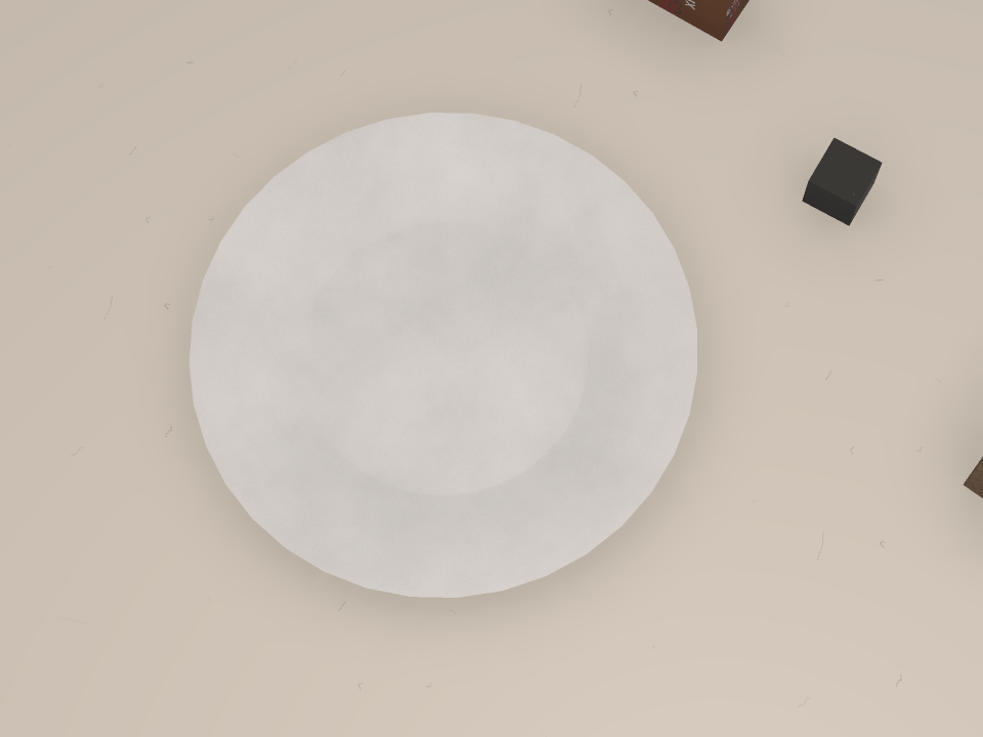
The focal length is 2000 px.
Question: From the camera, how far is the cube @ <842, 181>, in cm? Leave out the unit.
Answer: 88.5

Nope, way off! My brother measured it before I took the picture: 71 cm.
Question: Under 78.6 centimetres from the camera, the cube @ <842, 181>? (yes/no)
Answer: Yes.

